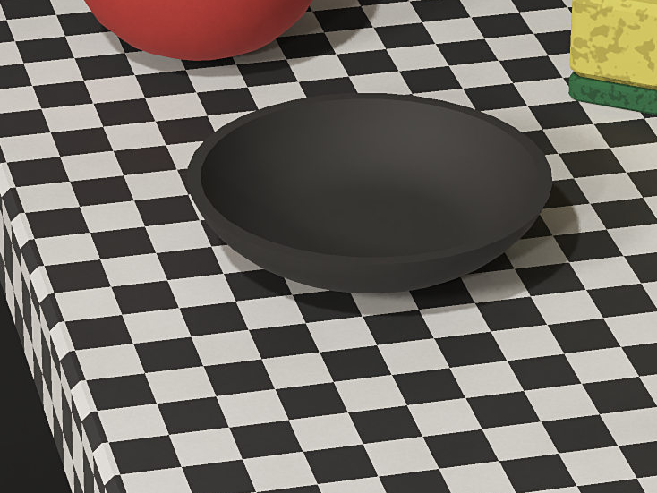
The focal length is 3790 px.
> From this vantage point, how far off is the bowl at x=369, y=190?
83.8 cm
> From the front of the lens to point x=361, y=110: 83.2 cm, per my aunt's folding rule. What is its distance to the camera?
83.2 cm
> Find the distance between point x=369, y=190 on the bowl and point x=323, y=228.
2 cm
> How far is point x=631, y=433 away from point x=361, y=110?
12.2 cm
